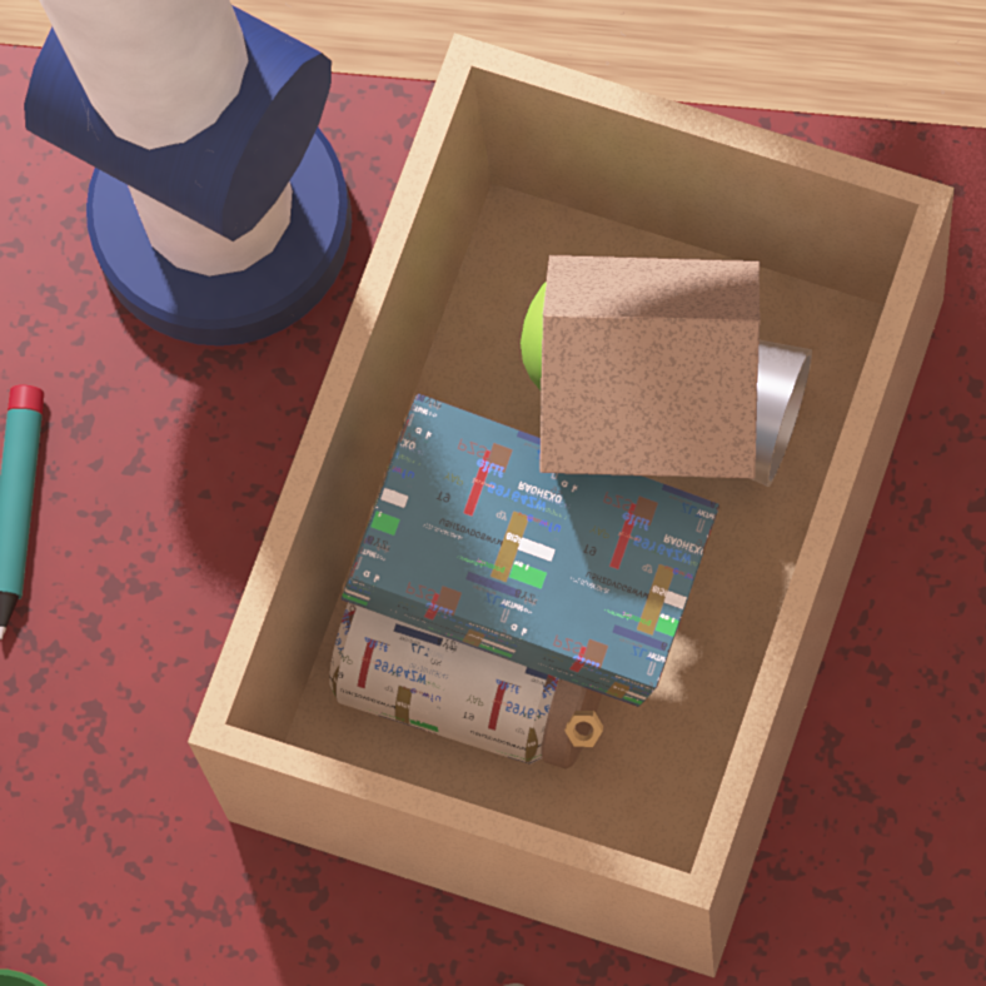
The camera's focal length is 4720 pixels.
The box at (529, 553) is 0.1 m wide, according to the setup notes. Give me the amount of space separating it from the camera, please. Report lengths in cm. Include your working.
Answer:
Actual size ~ 10.0 cm (your figure)
Opposite edges: (494, 655), (559, 473)
Size in the image = sqrt((559 - 494)**2 + (655 - 473)**2) = 193 px
Distance from the camera = focal length * actual size / size in the image = 4720 * 10.0 / 193 = 244.6 cm
